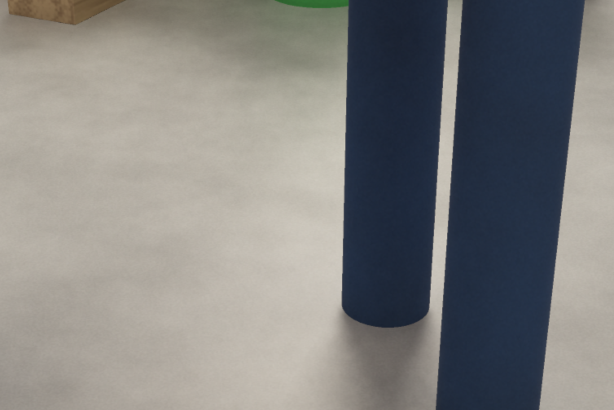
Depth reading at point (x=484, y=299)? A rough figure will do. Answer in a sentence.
The distance from the camera to point (x=484, y=299) is 31 centimeters.
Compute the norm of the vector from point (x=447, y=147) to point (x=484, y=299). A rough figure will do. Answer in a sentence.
In the real scene, point (x=447, y=147) and point (x=484, y=299) are separated by 20 centimeters, point to point.
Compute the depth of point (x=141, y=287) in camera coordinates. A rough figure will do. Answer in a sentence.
Measured from the camera, point (x=141, y=287) is 40 centimeters away.
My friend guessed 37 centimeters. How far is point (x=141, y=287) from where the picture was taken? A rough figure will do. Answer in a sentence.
The distance between the lens and point (x=141, y=287) is 40 centimeters.
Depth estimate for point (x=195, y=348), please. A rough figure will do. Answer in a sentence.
The range from the camera to point (x=195, y=348) is 37 centimeters.
